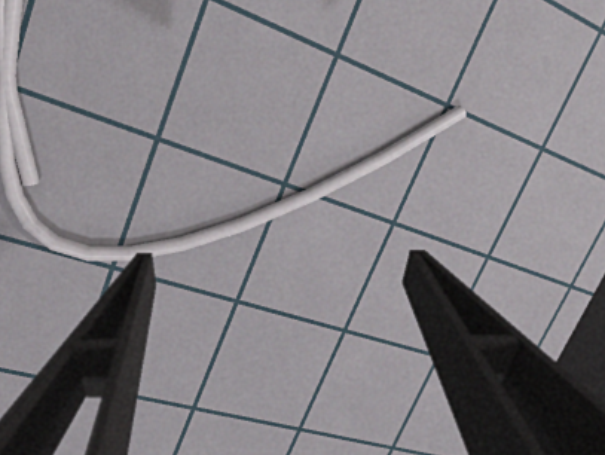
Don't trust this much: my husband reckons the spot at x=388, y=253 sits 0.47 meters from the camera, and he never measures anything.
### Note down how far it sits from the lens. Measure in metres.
The depth is 0.237 meters.

